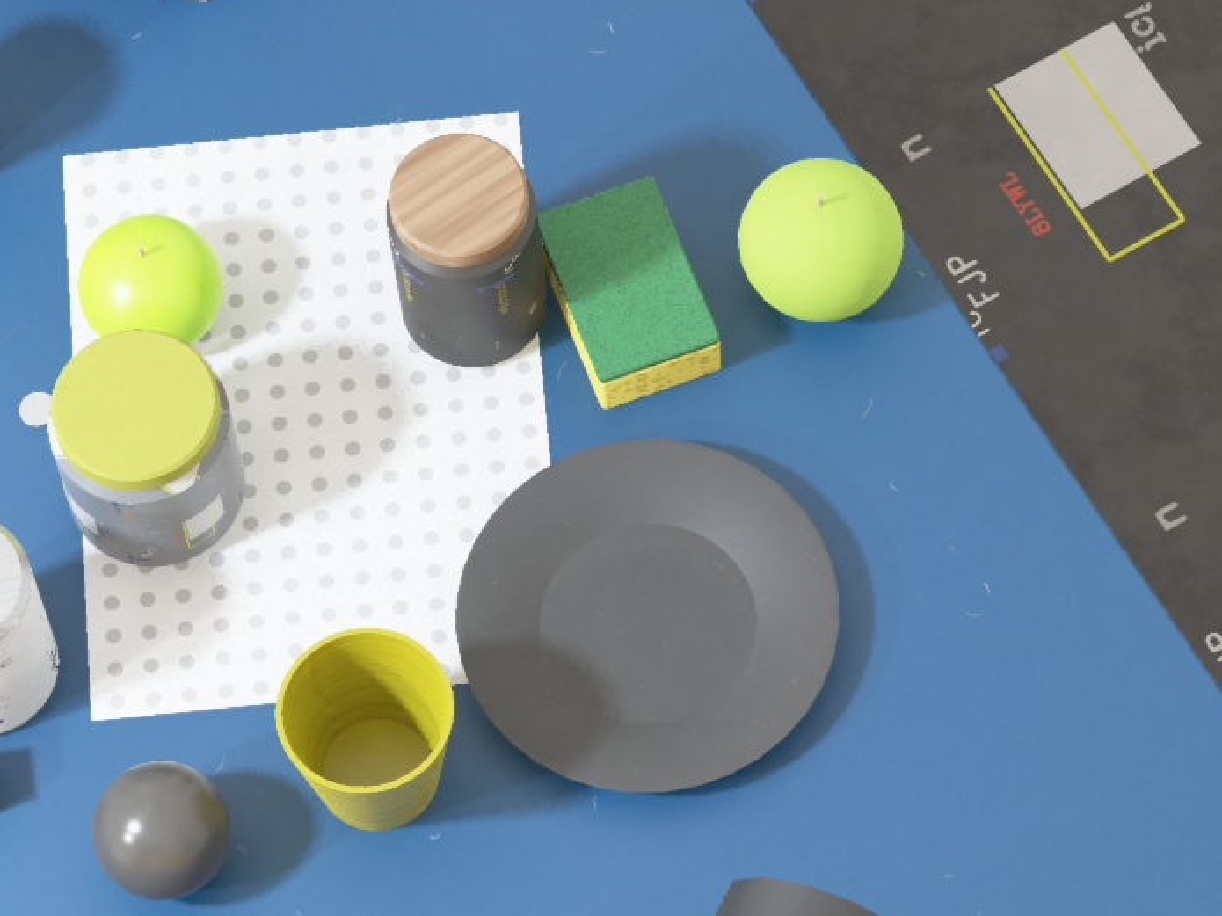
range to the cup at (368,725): 2.85 m
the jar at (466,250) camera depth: 2.83 m
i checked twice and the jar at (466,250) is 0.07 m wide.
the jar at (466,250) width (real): 0.07 m
